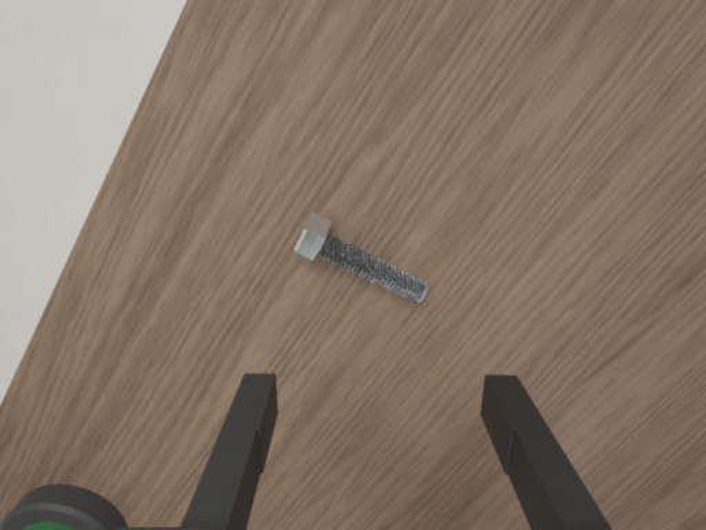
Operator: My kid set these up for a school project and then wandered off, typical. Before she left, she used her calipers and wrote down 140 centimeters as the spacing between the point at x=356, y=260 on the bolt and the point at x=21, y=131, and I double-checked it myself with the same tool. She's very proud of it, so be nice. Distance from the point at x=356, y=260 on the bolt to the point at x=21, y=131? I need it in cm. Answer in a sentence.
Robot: The direct distance between the point at x=356, y=260 on the bolt and the point at x=21, y=131 works out to 140cm.
